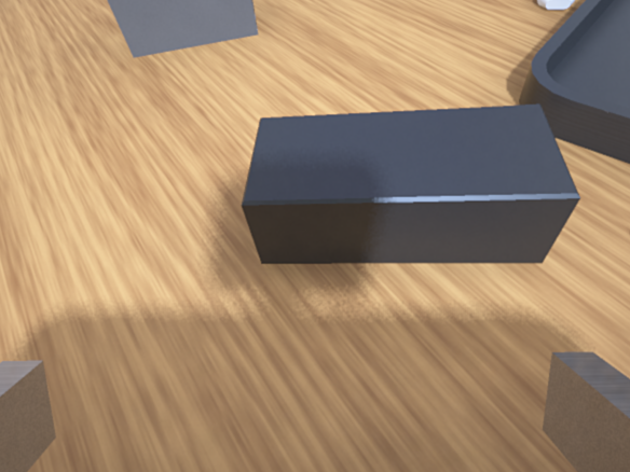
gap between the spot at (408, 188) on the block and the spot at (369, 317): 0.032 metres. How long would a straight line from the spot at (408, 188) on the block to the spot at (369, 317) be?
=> 0.032 metres
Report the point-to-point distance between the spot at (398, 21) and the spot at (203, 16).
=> 0.084 metres
